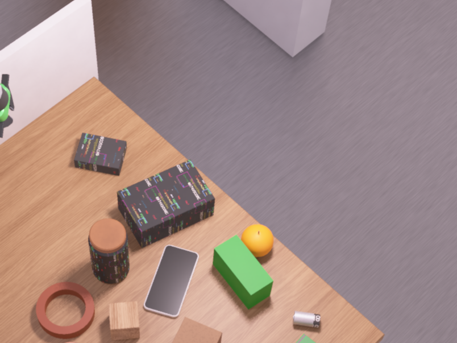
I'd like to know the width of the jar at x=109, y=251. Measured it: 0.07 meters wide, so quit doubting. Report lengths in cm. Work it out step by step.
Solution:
Real span = 7.0 cm (given)
No estimate is needed, so the answer is 7.0 cm.
